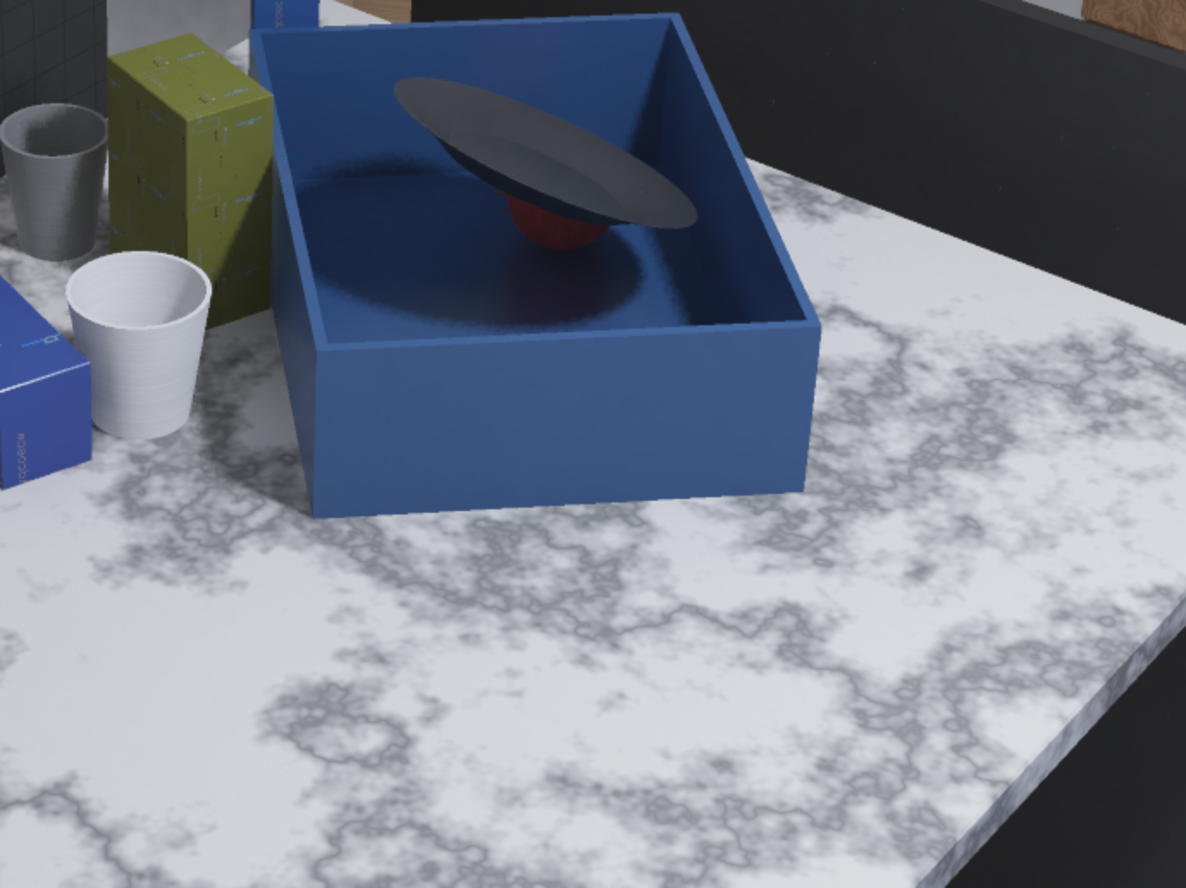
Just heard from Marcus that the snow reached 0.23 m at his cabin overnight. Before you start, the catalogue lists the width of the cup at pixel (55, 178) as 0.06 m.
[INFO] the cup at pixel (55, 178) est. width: 0.06 m.
